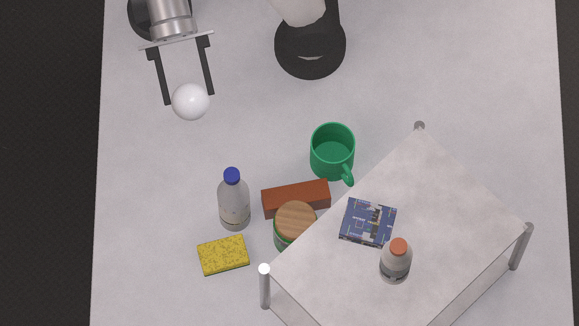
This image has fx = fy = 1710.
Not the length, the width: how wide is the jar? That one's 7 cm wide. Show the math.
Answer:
Real size = 7.0 cm (your figure)
There's nothing to calculate: the width is 7.0 cm.
